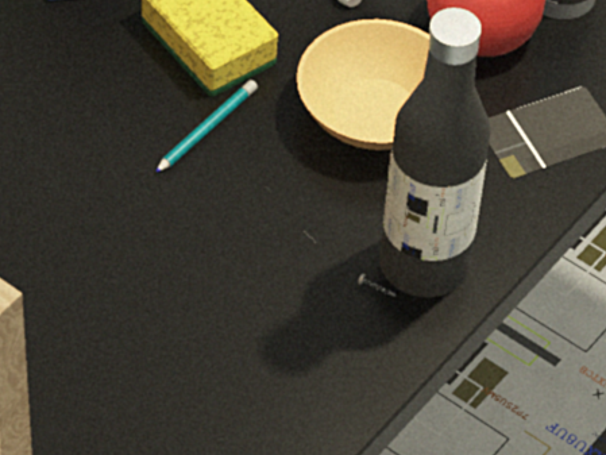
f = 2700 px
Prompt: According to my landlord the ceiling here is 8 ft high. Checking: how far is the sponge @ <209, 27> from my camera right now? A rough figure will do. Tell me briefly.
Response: Depth: 6 ft.

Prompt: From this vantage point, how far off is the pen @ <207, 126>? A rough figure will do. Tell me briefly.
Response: Somewhere near 6 ft.

